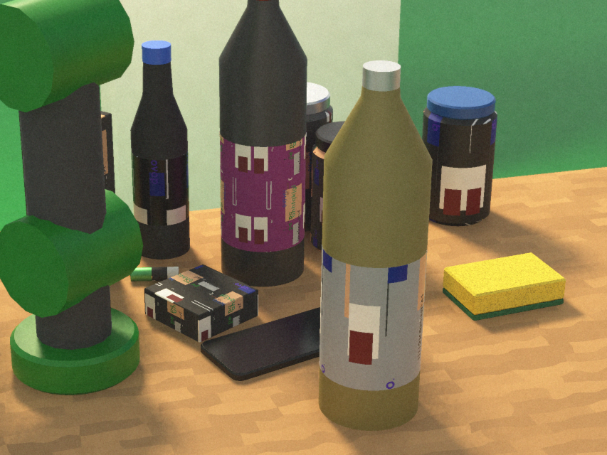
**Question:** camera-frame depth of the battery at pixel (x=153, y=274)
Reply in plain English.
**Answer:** The depth of the battery at pixel (x=153, y=274) is 1402 mm.

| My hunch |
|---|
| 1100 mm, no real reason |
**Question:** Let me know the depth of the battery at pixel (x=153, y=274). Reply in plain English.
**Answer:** The battery at pixel (x=153, y=274) has a depth from the camera of 1402 mm.

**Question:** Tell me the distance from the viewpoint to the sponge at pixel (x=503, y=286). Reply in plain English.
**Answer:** Along the camera's viewing axis, the sponge at pixel (x=503, y=286) is 1346 mm out.

